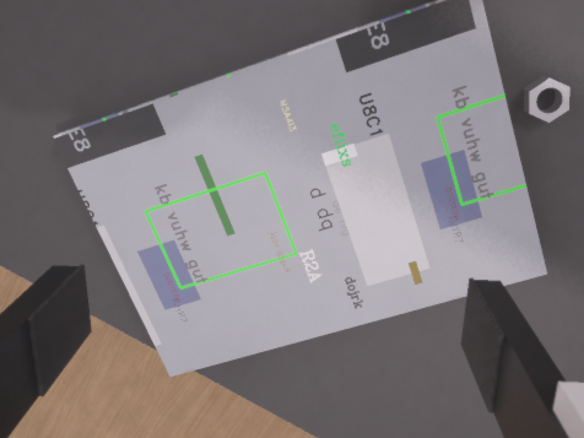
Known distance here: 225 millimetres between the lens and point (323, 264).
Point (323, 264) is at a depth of 225 millimetres.
